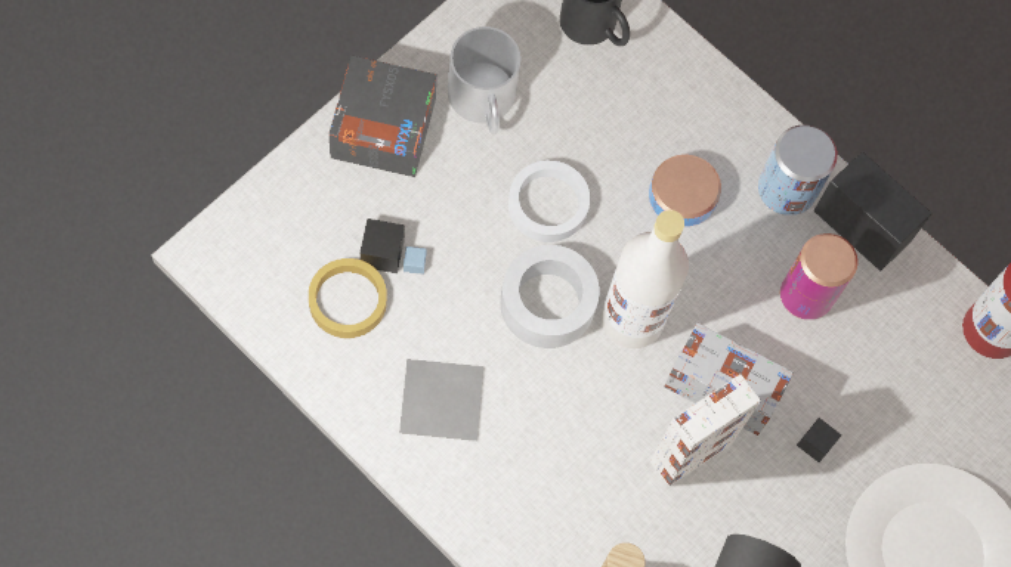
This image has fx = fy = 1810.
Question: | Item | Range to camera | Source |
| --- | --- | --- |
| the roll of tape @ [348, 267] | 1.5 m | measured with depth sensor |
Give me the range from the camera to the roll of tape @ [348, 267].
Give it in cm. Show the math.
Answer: Distance from the camera ≈ 150.0 cm (given)
There's nothing to calculate: the depth is 150.0 cm.
